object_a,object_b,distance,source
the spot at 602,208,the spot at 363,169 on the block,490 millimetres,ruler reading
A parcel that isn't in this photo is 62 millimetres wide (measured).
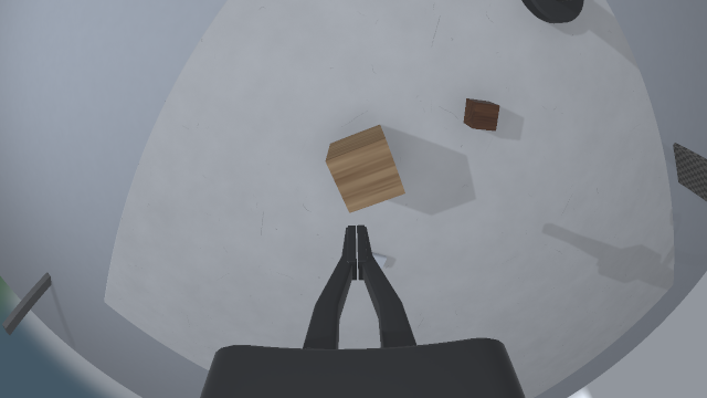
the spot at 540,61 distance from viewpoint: 316 millimetres.
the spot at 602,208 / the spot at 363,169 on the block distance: 490 millimetres.
